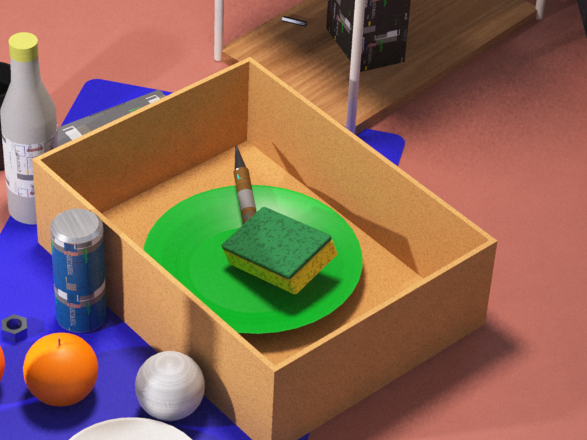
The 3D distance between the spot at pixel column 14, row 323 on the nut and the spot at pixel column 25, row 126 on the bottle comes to 0.2 m.
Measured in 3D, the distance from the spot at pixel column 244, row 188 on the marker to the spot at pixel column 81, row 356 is 0.3 m.
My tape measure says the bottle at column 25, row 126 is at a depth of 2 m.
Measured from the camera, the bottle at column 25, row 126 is 2 m away.
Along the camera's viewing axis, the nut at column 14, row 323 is 2 m out.
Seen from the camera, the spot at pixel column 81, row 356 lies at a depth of 1.9 m.
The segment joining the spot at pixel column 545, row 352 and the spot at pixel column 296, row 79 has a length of 0.5 m.
